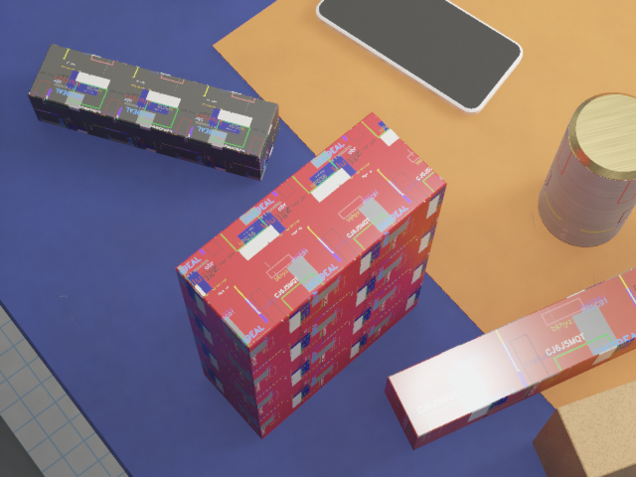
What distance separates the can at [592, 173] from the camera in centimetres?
~78.4 cm
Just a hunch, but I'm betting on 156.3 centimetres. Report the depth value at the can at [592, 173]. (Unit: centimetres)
~78.4 cm
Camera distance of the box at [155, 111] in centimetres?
~88.6 cm
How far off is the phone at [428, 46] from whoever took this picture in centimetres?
~94.7 cm
